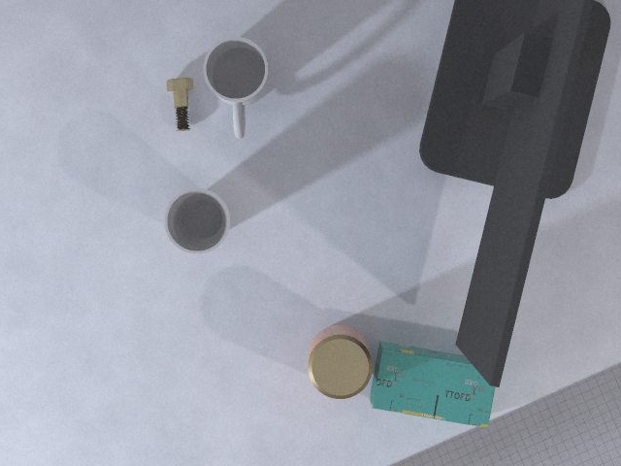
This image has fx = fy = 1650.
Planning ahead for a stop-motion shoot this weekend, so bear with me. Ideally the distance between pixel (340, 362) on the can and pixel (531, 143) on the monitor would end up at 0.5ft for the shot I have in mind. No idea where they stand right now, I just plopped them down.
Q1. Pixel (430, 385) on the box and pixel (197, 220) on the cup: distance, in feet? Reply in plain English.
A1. Straight-line distance, pixel (430, 385) on the box to pixel (197, 220) on the cup: 1ft.

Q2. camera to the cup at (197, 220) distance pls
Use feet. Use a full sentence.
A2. The camera depth at the cup at (197, 220) is 5.9ft.

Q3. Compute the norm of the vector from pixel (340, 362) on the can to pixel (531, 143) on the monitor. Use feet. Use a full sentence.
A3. Between pixel (340, 362) on the can and pixel (531, 143) on the monitor, the distance is 1.1ft.

